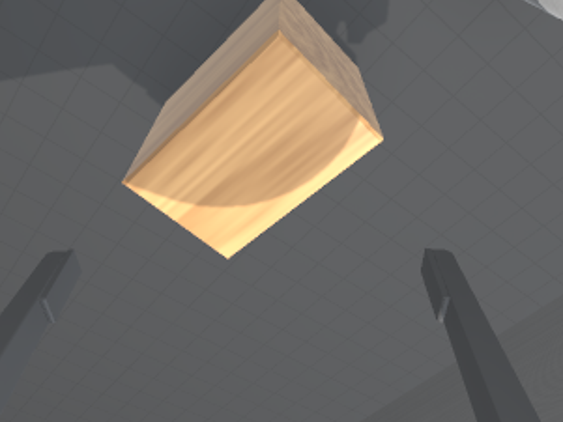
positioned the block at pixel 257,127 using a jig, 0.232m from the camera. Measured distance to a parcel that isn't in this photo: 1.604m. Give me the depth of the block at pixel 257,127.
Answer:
0.232m
